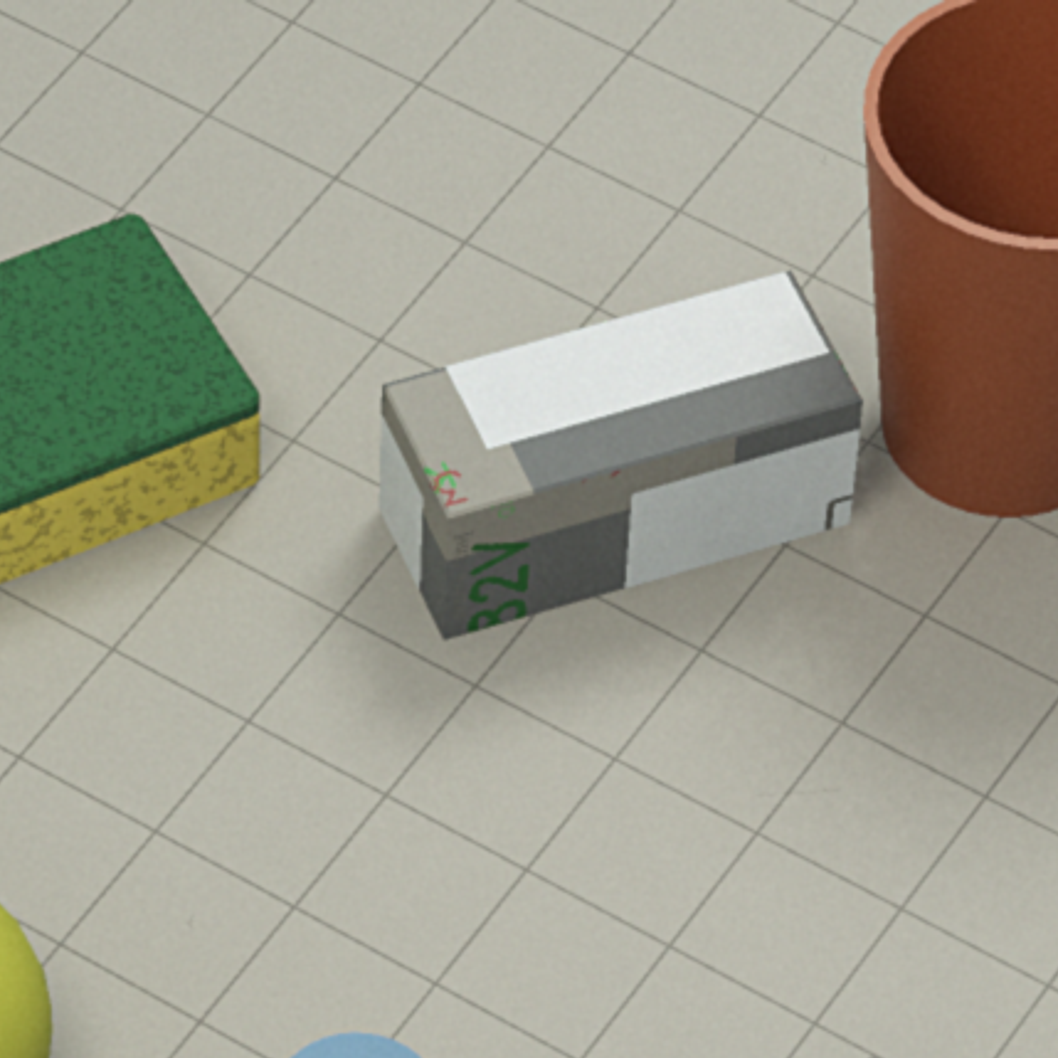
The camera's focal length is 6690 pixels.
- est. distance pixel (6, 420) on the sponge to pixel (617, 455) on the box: 0.14 meters
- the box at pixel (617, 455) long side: 0.11 meters
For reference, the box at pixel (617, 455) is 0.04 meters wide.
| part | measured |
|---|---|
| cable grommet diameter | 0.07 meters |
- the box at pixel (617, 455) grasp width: 0.04 meters
